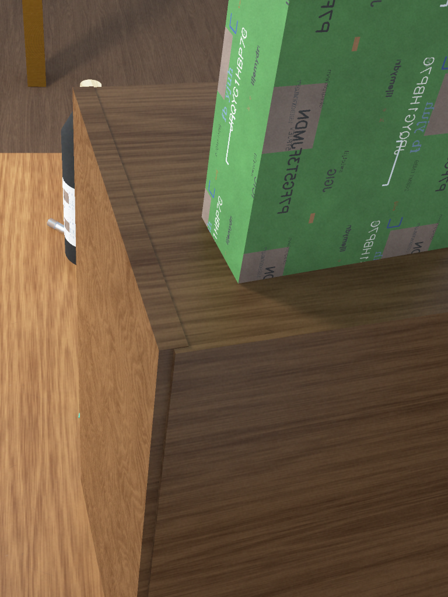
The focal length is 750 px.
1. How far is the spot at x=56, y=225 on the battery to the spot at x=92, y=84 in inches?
about 12.3 in
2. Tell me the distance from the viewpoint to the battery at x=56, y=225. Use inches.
about 51.2 in
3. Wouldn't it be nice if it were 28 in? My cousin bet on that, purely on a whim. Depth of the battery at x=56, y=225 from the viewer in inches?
about 51.2 in
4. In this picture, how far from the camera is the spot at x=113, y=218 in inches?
about 18.9 in
